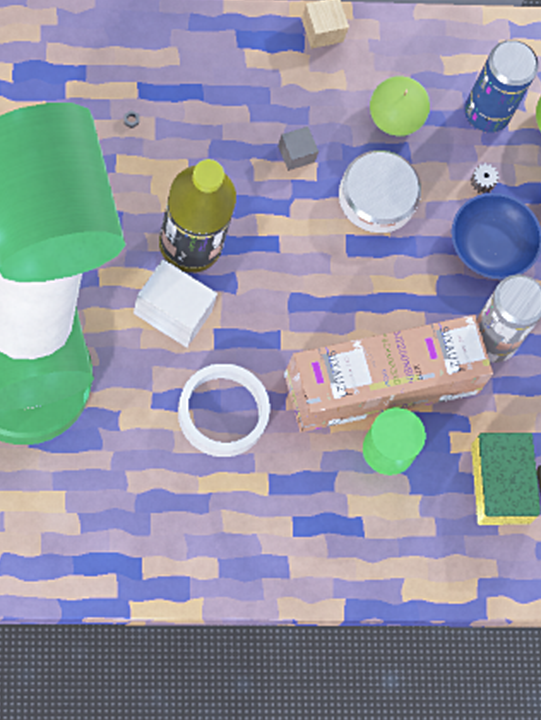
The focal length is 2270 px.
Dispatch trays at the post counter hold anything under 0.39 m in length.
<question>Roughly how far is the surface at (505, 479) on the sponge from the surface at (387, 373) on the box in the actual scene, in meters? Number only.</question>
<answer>0.16</answer>
